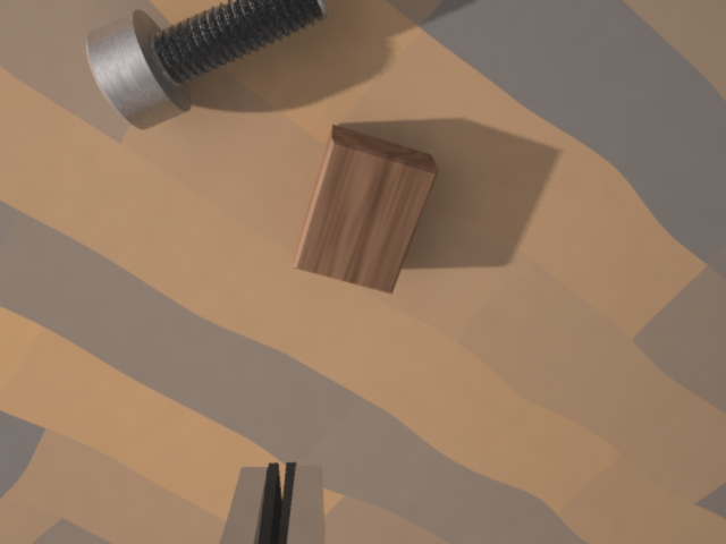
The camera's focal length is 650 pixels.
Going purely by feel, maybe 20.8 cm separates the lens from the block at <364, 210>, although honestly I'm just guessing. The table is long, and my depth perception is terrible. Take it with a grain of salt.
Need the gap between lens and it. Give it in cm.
It's roughly 15.4 cm from the lens.
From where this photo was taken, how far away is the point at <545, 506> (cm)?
Approximately 21.8 cm.
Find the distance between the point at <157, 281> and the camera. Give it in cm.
17.7 cm, roughly.
